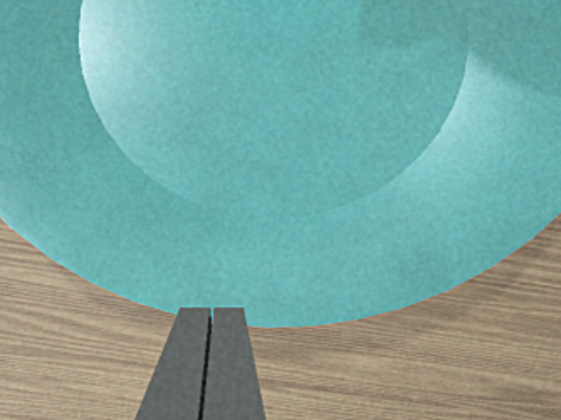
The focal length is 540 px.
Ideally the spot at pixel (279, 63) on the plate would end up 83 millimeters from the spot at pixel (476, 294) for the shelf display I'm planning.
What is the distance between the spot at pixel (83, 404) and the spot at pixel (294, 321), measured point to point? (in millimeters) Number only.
145
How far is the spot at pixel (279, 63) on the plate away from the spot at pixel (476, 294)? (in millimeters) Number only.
132
